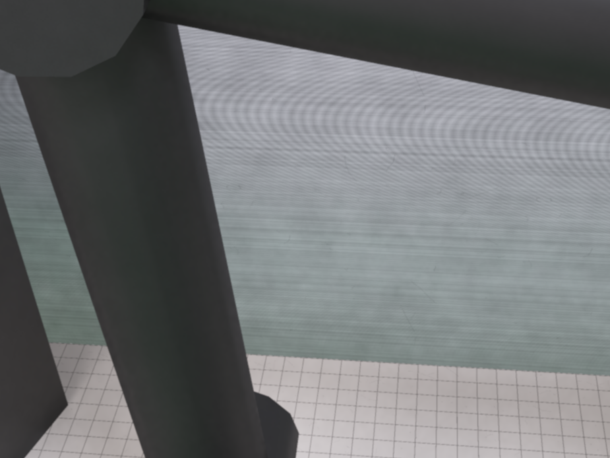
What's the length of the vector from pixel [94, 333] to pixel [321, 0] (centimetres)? 101.7 cm
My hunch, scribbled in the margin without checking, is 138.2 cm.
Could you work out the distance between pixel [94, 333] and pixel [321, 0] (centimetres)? 101.7 cm
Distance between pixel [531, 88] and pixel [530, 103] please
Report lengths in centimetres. 61.5 cm
